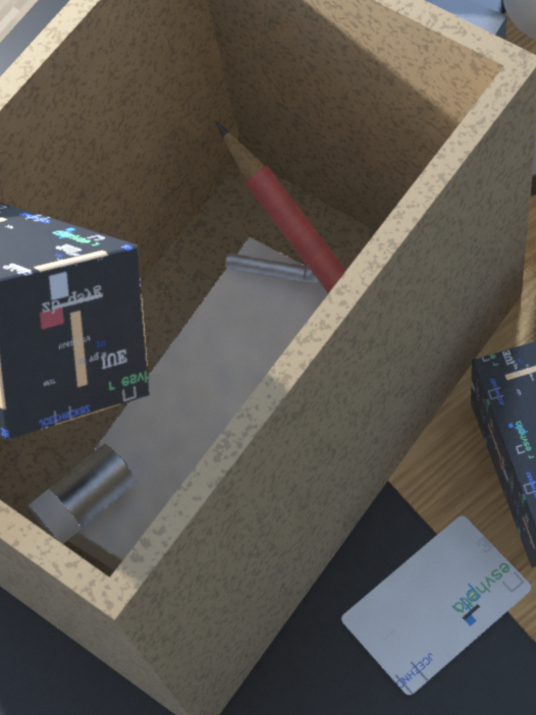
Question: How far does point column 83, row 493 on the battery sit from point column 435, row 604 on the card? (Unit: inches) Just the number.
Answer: 7.5

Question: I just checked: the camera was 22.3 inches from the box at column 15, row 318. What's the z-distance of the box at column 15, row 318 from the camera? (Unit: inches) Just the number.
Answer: 22.3

